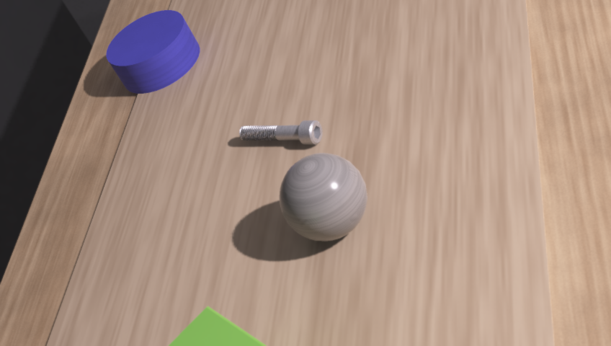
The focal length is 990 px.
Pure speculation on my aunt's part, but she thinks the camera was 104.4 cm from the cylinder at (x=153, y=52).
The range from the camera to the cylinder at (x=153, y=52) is 59.6 cm.
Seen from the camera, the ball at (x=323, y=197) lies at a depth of 42.7 cm.
